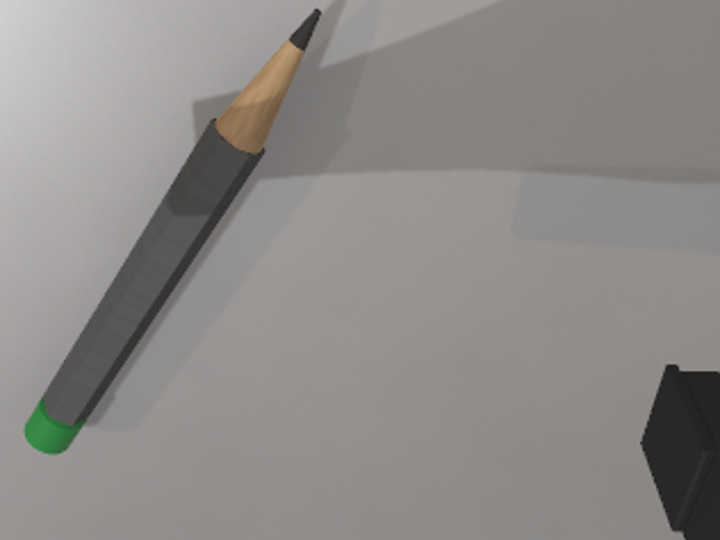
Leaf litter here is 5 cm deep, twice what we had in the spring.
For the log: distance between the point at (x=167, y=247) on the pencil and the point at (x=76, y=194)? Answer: 2.1 cm
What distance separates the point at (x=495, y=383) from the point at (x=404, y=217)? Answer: 4.5 cm
